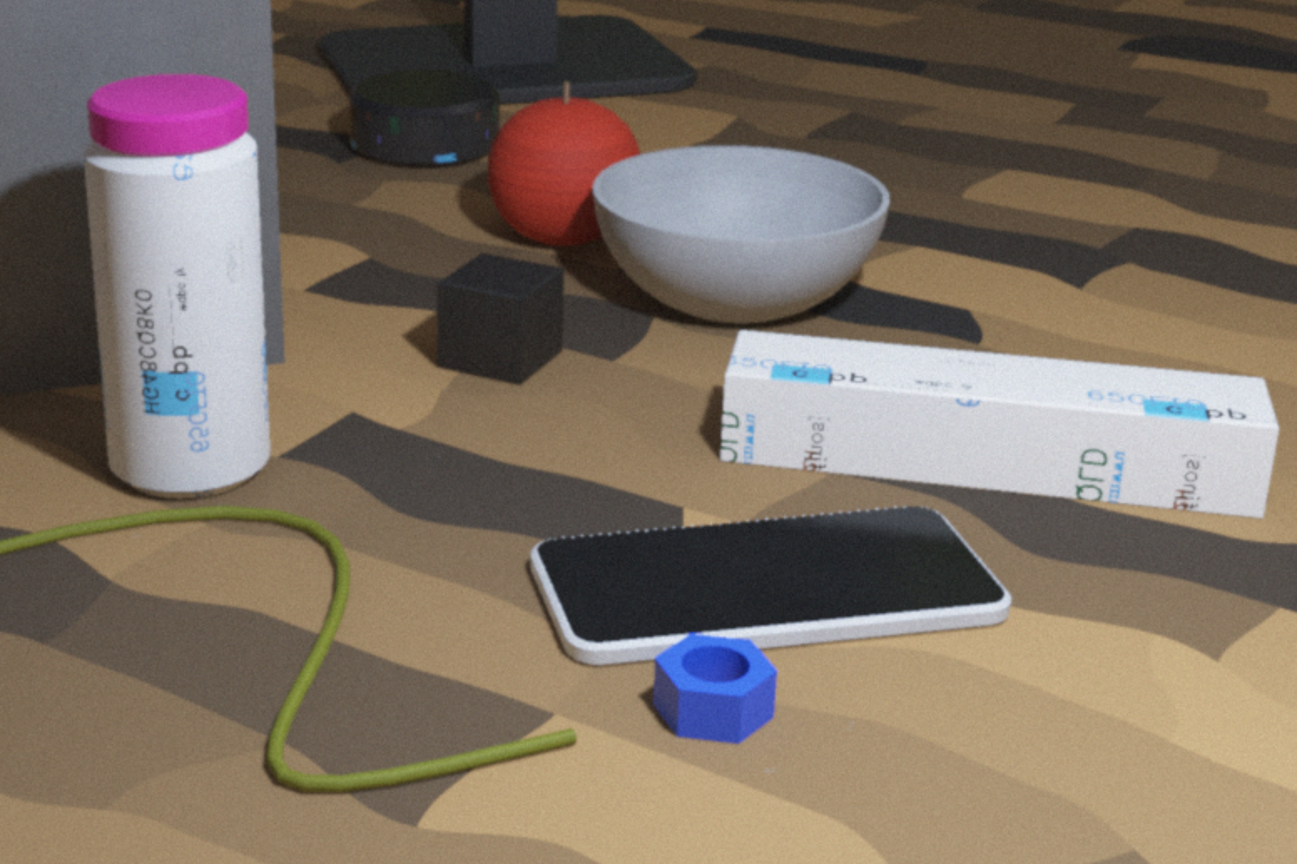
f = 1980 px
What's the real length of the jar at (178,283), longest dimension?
0.154 m
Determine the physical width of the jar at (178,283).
0.059 m
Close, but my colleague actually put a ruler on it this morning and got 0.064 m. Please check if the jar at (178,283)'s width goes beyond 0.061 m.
yes
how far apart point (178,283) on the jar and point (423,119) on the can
0.44 m
